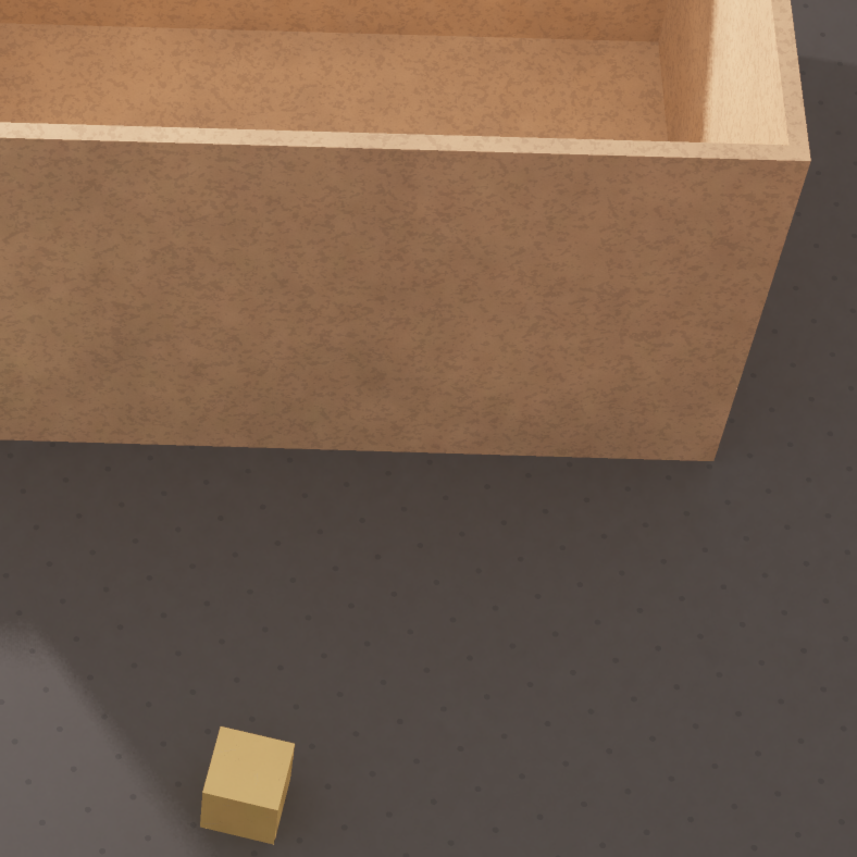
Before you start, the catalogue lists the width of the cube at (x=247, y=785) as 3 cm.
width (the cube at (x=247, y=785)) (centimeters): 3
